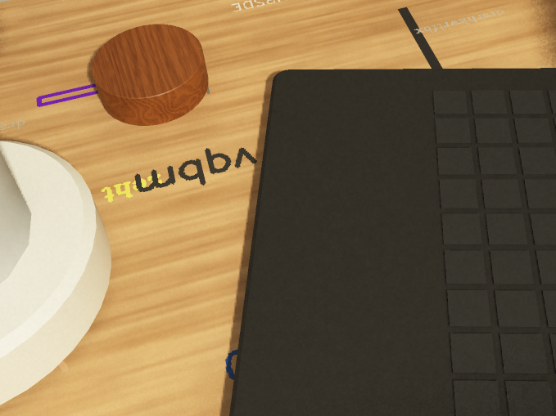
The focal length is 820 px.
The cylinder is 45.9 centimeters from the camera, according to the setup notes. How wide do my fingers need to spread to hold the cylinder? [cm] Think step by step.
Depth = 45.9 cm, as given
Opposite edges: (98, 92), (203, 57)
Span in the image = sqrt((203 - 98)^2 + (92 - 57)^2) = 111 px
Actual span = depth * span in the image / focal length = 45.9 * 111 / 820 = 6.2 cm
